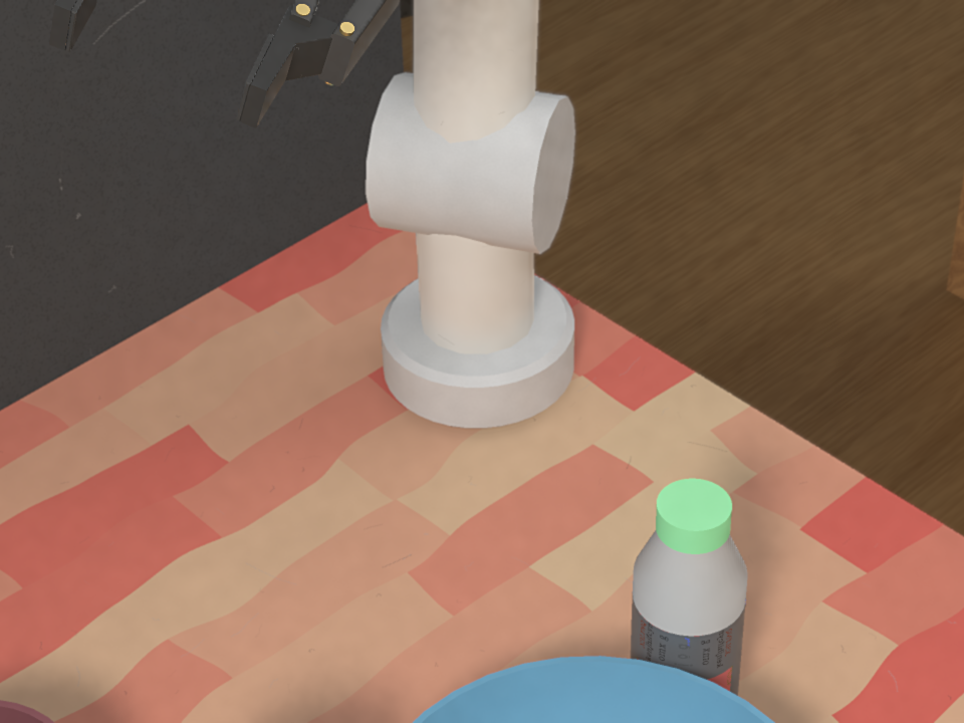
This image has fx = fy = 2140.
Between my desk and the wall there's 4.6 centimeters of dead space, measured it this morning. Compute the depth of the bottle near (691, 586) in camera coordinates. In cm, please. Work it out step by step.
Real size ≈ 8.2 cm
Edges: (682, 670), (698, 479)
Size in the image = √((698 − 682)² + (670 − 479)²) = 192 px
Distance = focal length × real size / size in the image = 2140 × 8.2 / 192 = 91.4 cm
